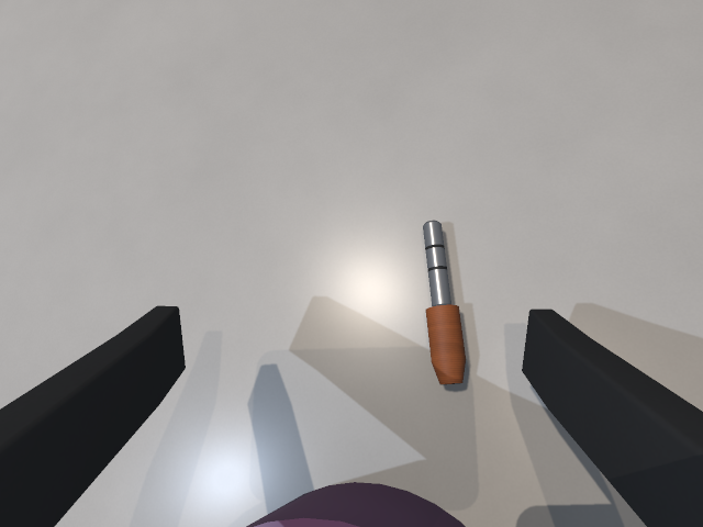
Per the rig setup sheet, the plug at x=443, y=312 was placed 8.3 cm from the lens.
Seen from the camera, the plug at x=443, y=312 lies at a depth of 8.3 cm.
